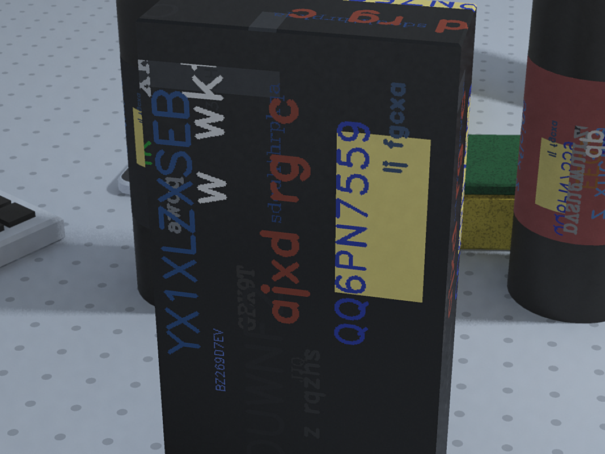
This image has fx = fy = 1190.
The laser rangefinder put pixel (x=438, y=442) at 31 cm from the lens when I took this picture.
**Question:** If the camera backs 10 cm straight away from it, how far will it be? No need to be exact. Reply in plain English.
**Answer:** That would be 41 cm.

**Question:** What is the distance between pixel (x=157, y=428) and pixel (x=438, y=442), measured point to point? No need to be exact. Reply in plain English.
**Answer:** I get 11 cm.

